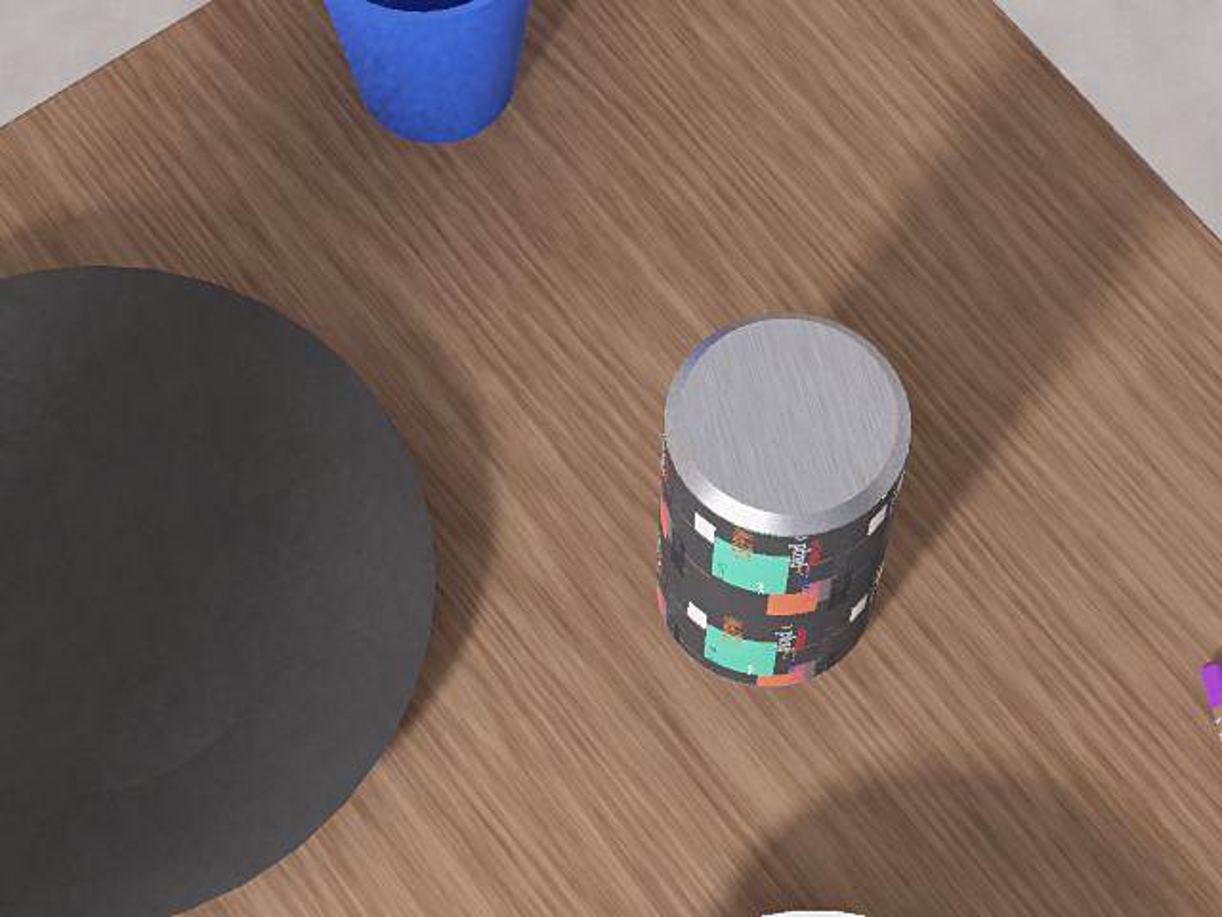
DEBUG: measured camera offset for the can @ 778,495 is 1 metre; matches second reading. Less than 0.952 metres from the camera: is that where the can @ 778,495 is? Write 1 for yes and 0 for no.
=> 0
